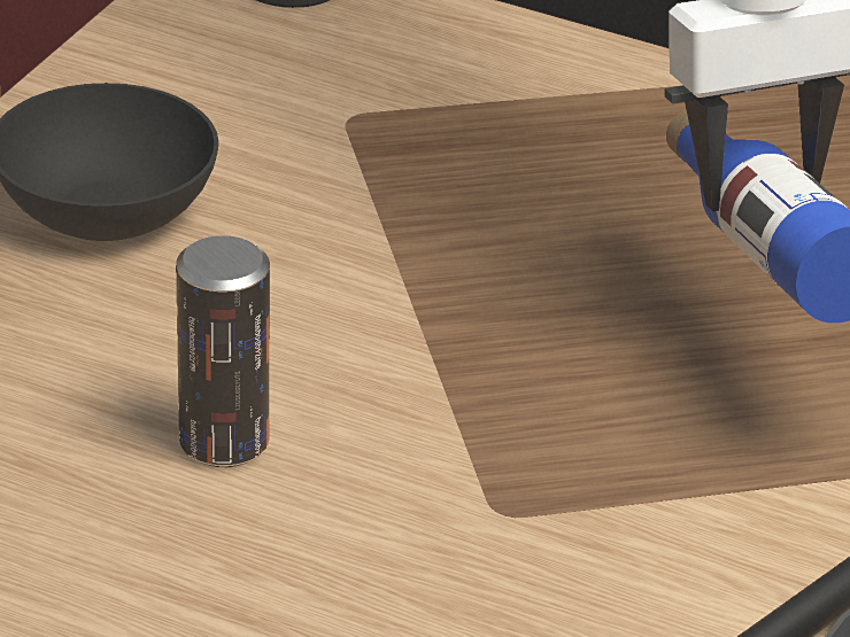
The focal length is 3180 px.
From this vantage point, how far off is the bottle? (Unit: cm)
182 cm
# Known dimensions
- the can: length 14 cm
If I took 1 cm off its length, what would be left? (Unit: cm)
13 cm
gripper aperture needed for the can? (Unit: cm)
5 cm
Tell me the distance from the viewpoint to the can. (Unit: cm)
182 cm
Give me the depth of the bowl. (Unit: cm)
211 cm
